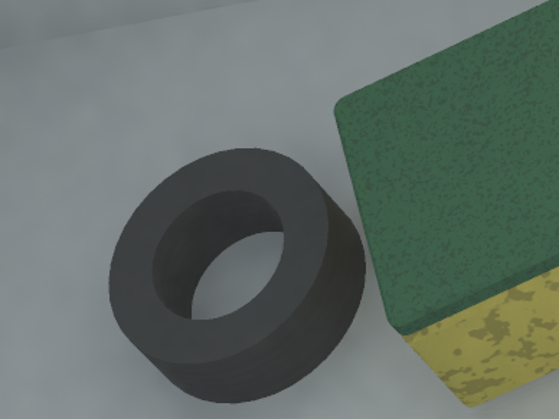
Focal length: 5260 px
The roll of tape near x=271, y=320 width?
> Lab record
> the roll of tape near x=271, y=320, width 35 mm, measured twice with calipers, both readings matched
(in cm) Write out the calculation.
Actual size ≈ 3.5 cm (given)
Answer: 3.5 cm
